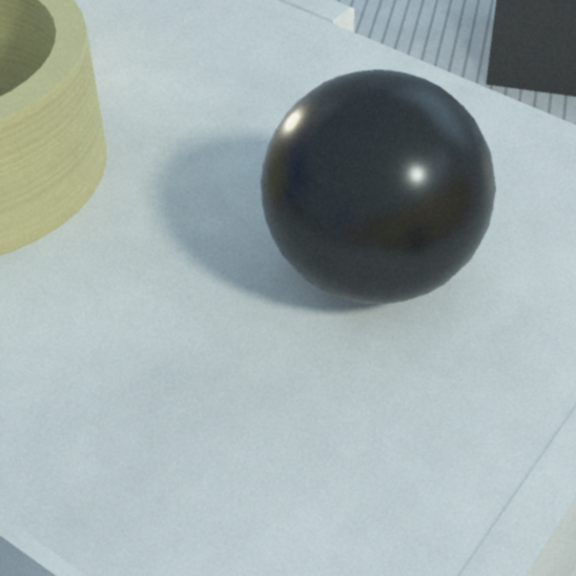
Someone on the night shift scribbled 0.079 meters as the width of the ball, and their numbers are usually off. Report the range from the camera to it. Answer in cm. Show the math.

Real size ≈ 6.4 cm
Opposite edges: (263, 163), (492, 209)
Size in the image = √((492 - 263)² + (209 - 163)²) = 234 px
Focal length ≈ 1130 px
Depth = focal length · real size / size in the image = 1130 · 6.4 / 234 = 30.9 cm
